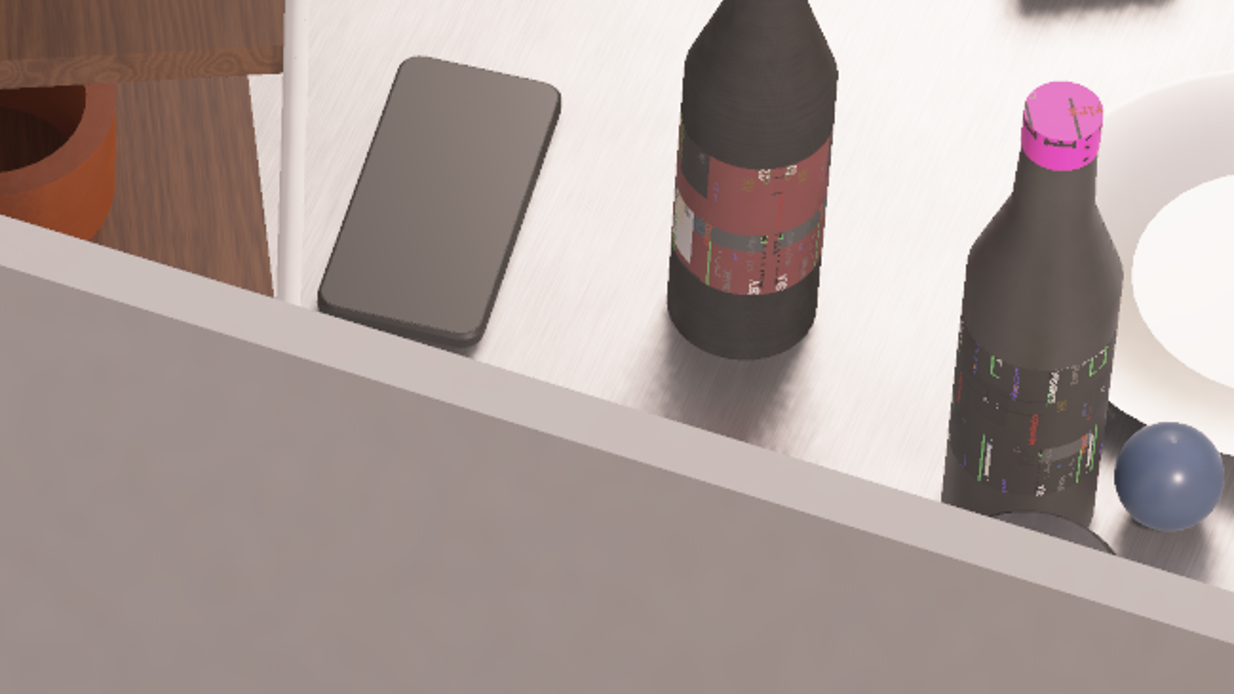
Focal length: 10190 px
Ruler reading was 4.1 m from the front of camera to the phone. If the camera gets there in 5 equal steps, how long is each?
That would be 0.82 m.
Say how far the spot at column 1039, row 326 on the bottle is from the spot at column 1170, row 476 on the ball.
0.12 m
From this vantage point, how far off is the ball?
That's 3.97 m.
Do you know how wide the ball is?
0.04 m wide.
